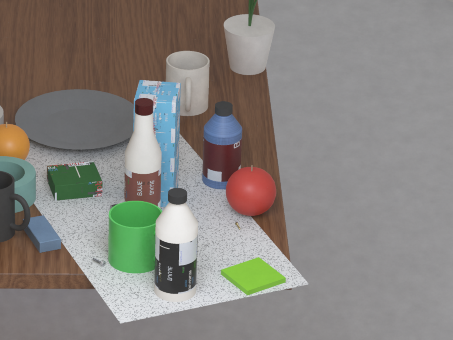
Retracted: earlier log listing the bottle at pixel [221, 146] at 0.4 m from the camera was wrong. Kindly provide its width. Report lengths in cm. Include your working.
Distance ≈ 430.3 cm
Edge pixels: (203, 144), (241, 145)
Span in pixels = √((241 - 203)² + (145 - 144)²) = 38 px
Focal length ≈ 2550 px
Actual span = distance · span in pixels / focal length = 430.3 · 38 / 2550 = 6.4 cm
